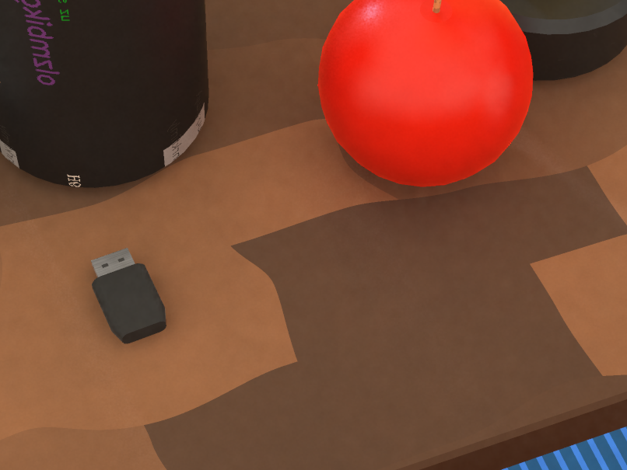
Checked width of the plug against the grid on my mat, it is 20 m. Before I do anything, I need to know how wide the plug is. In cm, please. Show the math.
20 m can't be right, so I'll go by the picture.
Distance from the camera ≈ 48.3 cm
Edges: (101, 306), (153, 283)
Size in pixels = √((153 − 101)² + (306 − 283)²) = 57 px
Focal length ≈ 1370 px
Actual size = distance from the camera × size in pixels ÷ focal length = 48.3 × 57 ÷ 1370 = 2.0 cm
